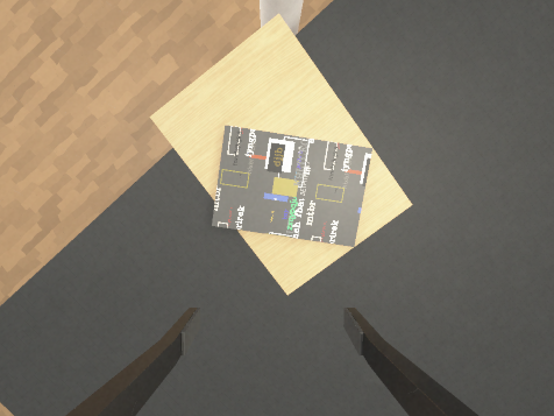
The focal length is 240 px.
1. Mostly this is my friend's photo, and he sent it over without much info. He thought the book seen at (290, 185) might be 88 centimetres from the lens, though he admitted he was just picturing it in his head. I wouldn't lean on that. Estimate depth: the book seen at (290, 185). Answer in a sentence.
The camera is separated from the book seen at (290, 185) by 40.4 centimetres.
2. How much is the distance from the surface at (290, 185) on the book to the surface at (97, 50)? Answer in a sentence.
The segment joining the surface at (290, 185) on the book and the surface at (97, 50) has a length of 144.3 centimetres.
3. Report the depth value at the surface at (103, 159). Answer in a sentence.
The camera is separated from the surface at (103, 159) by 124.2 centimetres.
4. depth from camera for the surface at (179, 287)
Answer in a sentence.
The distance between the lens and the surface at (179, 287) is 42.9 centimetres.
